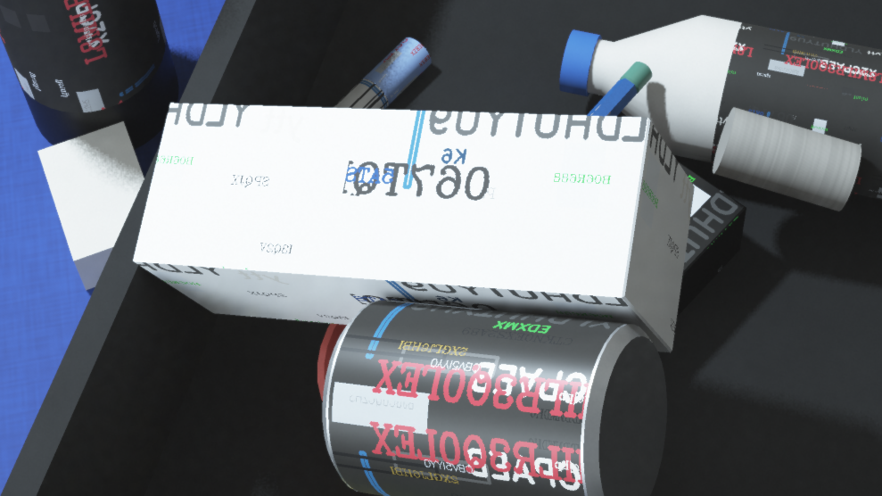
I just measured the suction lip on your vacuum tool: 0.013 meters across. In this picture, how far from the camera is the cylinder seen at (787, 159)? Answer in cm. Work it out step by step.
Physical span ≈ 3.0 cm
Endpoints: (777, 192), (797, 127)
Span in pixels = √((797 - 777)² + (192 - 127)²) = 68 px
Focal length ≈ 1860 px
Depth = focal length · physical span / span in pixels = 1860 · 3.0 / 68 = 82.1 cm
